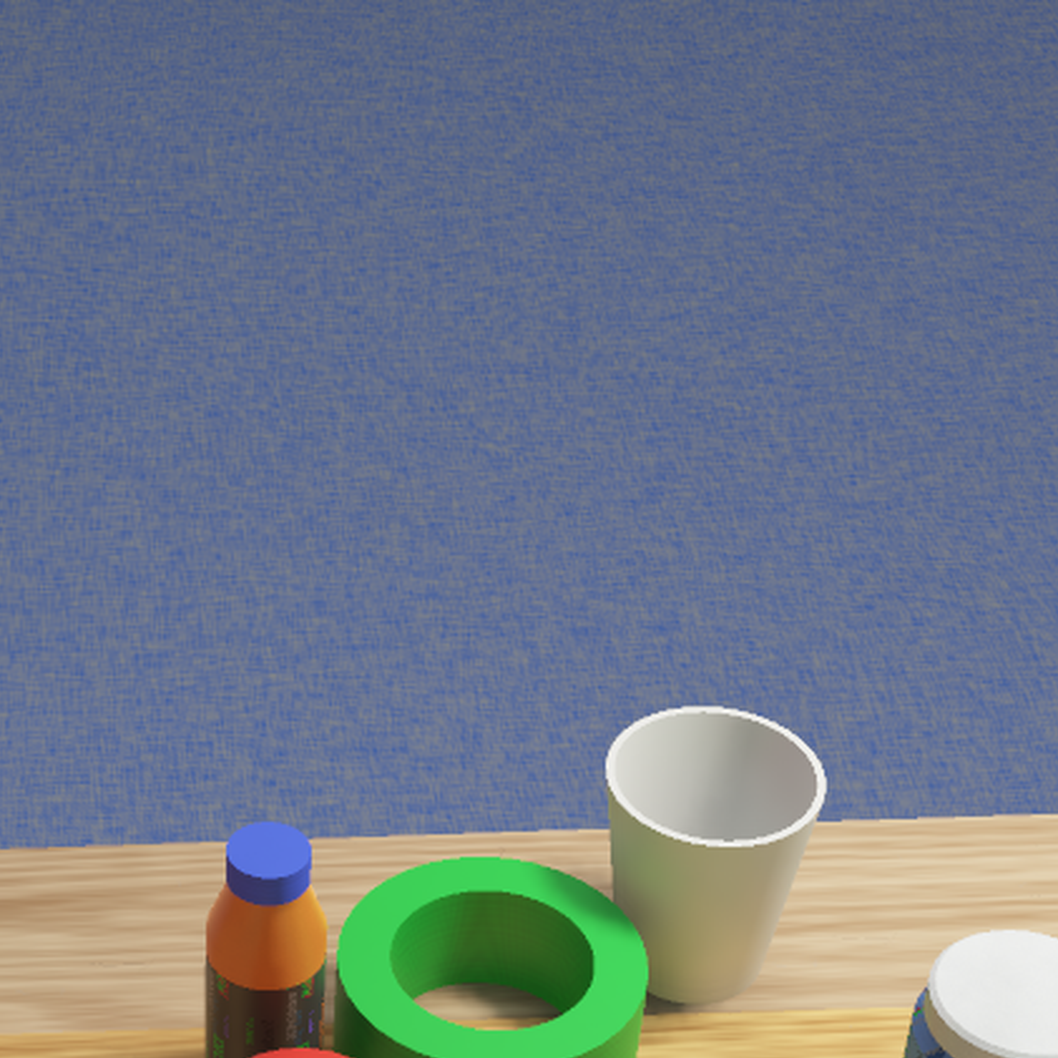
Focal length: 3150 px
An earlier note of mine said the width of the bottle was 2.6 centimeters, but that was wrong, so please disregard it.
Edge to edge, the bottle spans 4.2 centimeters.
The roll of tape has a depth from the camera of 121.2 centimeters.
